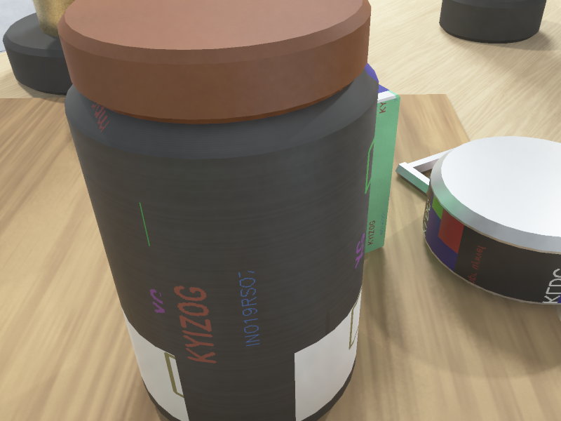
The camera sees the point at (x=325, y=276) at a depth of 136 millimetres.
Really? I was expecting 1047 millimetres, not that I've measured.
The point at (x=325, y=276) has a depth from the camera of 136 millimetres.
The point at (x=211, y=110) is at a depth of 102 millimetres.
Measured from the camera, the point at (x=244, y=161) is 106 millimetres away.
